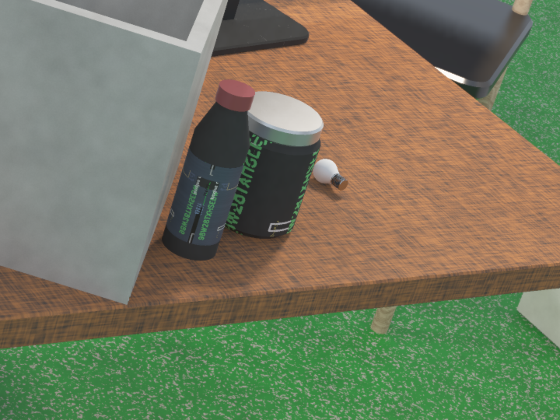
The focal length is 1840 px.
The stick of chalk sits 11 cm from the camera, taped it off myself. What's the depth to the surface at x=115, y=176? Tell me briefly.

The camera sees the surface at x=115, y=176 at a depth of 139 cm.

